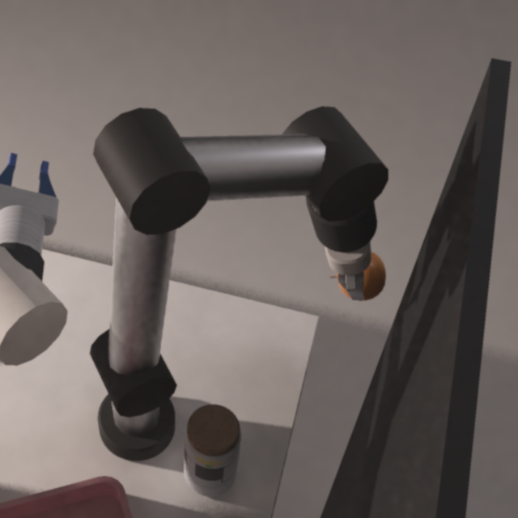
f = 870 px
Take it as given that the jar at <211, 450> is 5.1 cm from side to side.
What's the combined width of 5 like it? 25.5 cm
